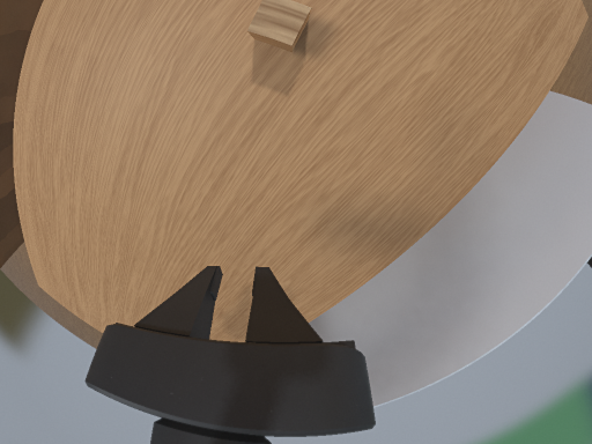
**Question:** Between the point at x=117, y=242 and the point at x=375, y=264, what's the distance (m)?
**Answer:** 0.361 meters.

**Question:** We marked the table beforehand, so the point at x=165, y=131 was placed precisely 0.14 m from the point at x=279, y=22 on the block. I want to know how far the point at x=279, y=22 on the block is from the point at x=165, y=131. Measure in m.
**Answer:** 0.14 meters.

